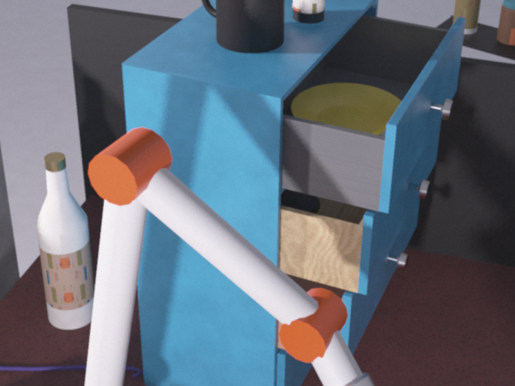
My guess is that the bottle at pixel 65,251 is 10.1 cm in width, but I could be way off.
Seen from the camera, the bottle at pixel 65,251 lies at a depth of 139.5 cm.
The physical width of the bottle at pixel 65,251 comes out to 7.4 cm.
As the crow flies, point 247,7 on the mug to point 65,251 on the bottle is 52.7 cm.
